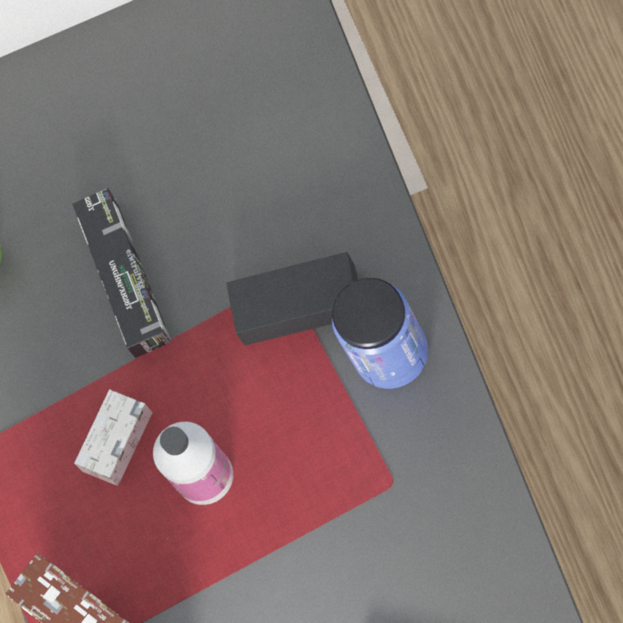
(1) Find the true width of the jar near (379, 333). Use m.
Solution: 0.08
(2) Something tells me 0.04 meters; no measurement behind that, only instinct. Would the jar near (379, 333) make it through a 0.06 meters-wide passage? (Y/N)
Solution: N.
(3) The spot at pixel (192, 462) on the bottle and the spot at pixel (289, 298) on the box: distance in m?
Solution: 0.24
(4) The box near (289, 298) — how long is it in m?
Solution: 0.13
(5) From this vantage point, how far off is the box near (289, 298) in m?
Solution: 3.28
